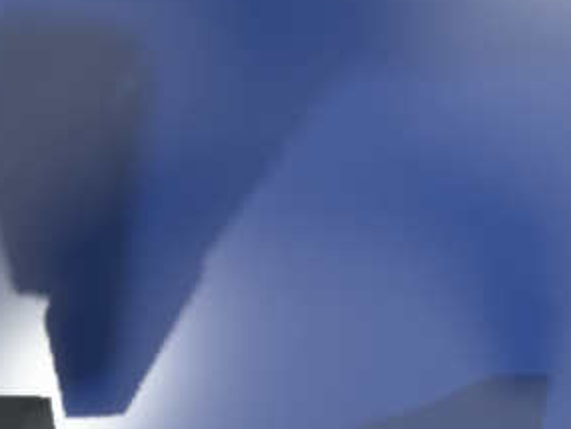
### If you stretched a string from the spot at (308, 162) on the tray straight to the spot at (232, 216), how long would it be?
0.5 in

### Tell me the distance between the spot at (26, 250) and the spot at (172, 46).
1.3 in

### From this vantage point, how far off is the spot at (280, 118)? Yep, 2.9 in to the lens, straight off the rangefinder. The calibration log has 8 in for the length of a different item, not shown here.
2.9 in

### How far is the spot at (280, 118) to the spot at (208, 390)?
1.6 in

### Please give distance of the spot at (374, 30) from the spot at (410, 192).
0.8 in

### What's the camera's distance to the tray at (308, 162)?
3 in

